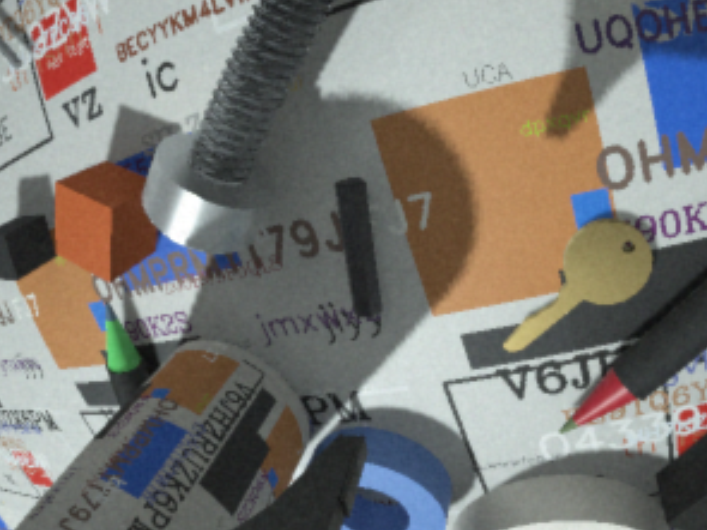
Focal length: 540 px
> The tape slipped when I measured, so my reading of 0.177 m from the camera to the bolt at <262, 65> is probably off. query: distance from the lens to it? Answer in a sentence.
That's 0.13 m.
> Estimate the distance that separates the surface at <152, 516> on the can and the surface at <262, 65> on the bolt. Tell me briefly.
0.121 m or so.
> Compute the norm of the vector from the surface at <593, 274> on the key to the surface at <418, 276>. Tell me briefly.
0.054 m
